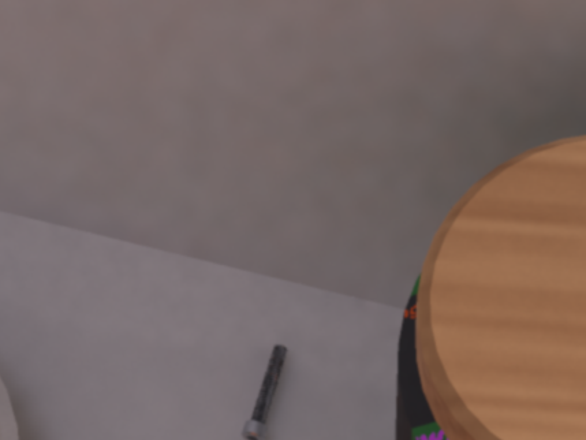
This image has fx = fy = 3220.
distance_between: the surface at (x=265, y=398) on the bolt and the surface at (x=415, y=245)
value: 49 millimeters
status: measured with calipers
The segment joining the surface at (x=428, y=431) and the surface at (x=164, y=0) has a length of 109 millimeters.
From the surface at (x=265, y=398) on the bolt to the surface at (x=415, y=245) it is 49 millimeters.
